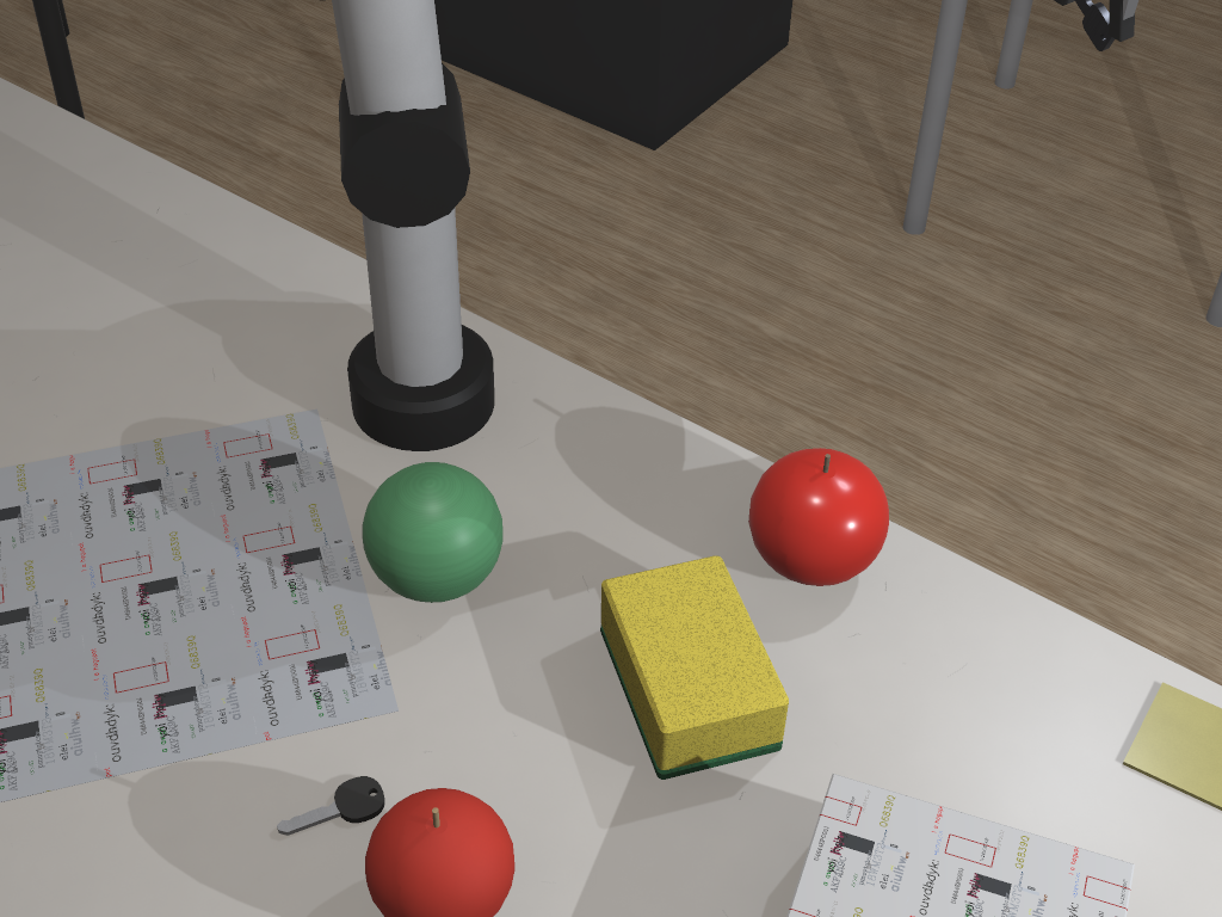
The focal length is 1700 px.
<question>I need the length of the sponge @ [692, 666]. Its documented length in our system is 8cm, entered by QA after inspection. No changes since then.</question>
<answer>8cm</answer>
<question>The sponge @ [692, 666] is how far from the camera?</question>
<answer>Around 63cm</answer>
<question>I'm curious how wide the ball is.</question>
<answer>Around 5cm</answer>
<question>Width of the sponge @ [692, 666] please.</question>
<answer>Around 5cm</answer>
